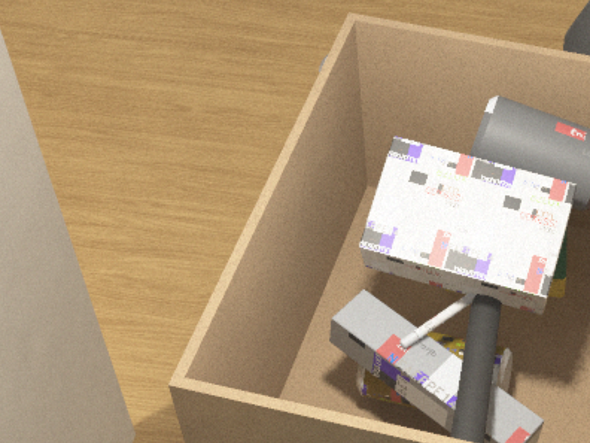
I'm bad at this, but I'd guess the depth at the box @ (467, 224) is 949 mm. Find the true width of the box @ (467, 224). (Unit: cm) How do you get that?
Distance: about 109.0 cm
Opposite edges: (448, 288), (483, 159)
Span in the image = sqrt((483 - 448)^2 + (288 - 159)^2) = 134 px
Focal length: about 1350 px
Physical span = distance * span in the image / focal length = 109.0 * 134 / 1350 = 10.8 cm
